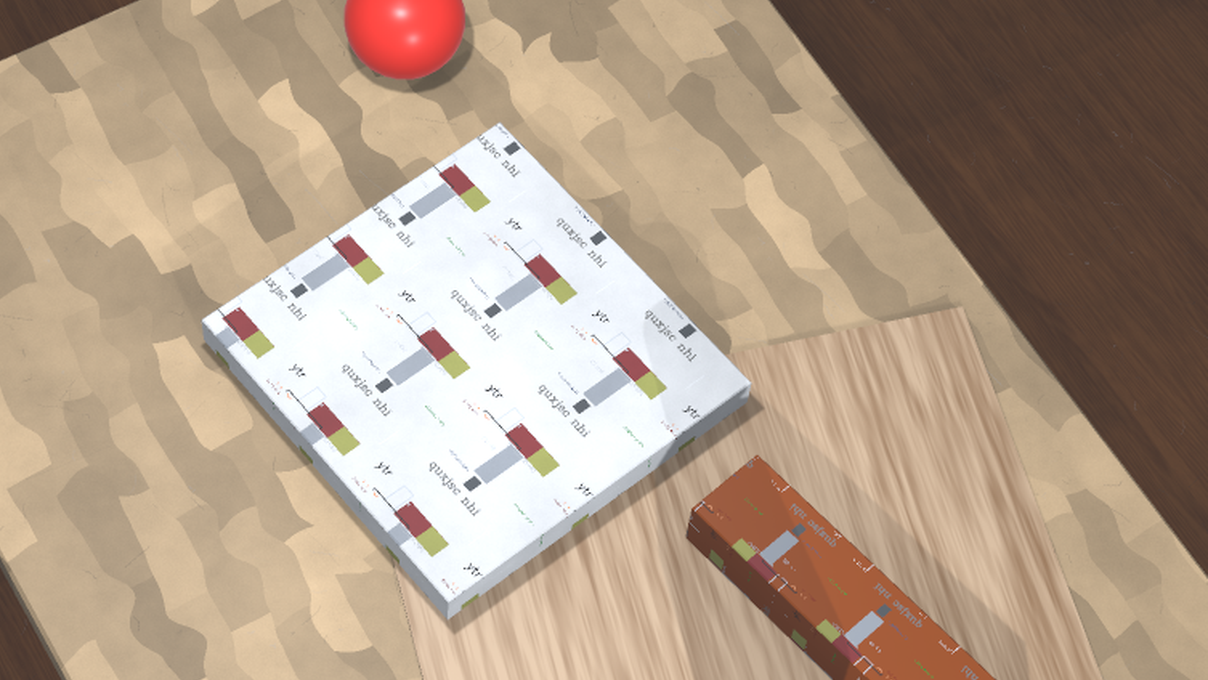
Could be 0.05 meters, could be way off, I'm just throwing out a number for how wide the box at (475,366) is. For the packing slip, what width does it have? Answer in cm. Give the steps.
Depth ≈ 140.3 cm
Edges: (330, 485), (612, 240)
Size in pixels = sqrt((612 - 330)^2 + (485 - 240)^2) = 374 px
Focal length ≈ 2770 px
Physical size = depth * size in pixels / focal length = 140.3 * 374 / 2770 = 18.9 cm
